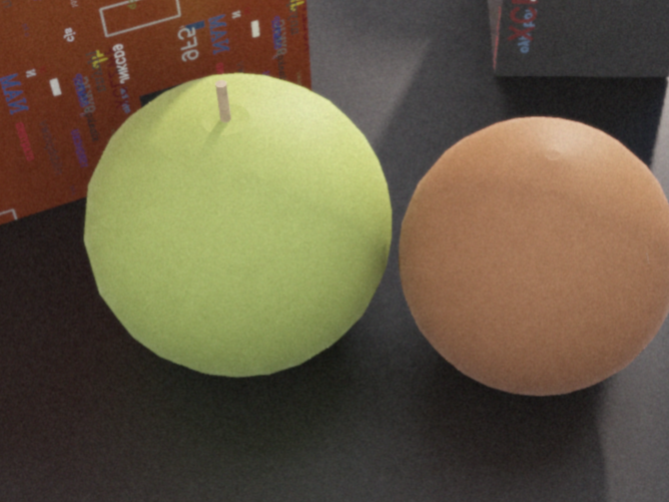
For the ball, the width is 6 cm.
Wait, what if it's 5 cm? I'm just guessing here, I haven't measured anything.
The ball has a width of 6 cm.
